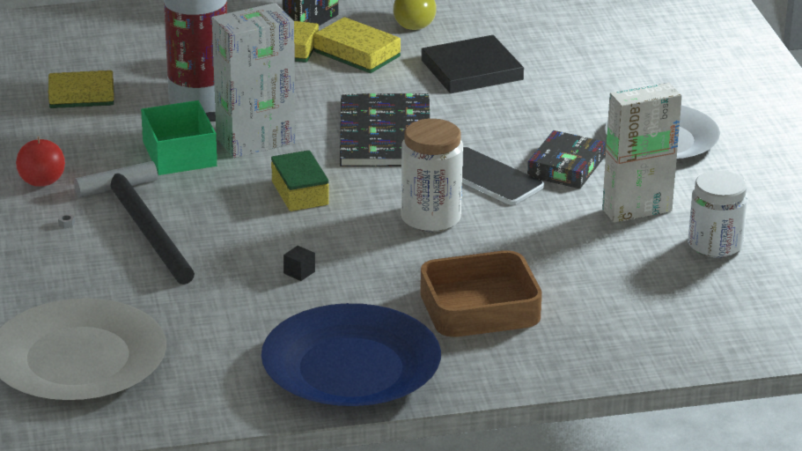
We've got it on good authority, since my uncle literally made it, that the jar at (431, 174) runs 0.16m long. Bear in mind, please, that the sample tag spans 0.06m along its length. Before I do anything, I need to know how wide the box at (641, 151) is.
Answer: 0.1m.
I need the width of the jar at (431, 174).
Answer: 0.08m.
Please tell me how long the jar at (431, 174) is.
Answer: 0.16m.
